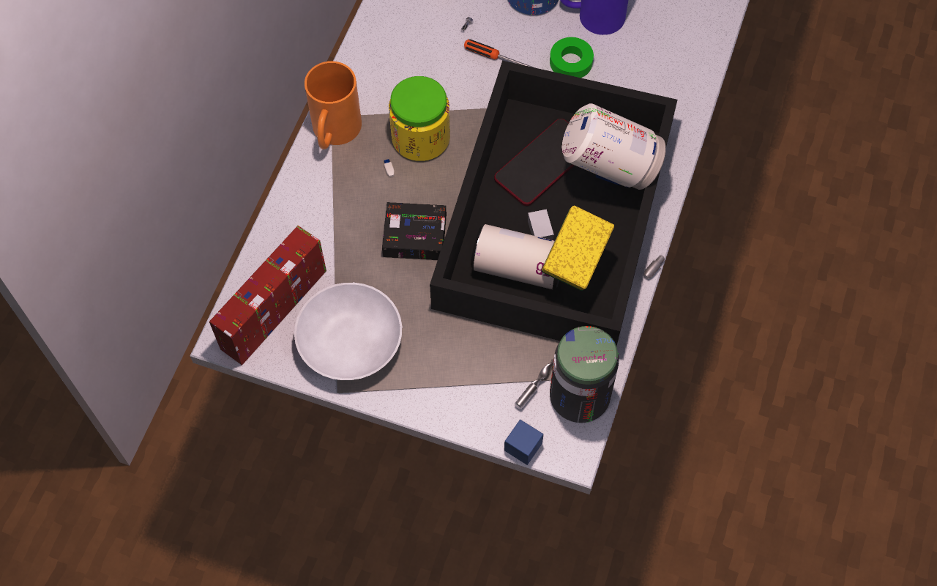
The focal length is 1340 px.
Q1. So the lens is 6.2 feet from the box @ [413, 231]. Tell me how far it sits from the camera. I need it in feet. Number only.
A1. 6.2

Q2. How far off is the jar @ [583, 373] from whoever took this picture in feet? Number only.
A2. 5.5

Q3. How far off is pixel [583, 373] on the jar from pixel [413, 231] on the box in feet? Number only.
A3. 1.2

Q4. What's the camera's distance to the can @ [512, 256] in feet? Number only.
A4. 6

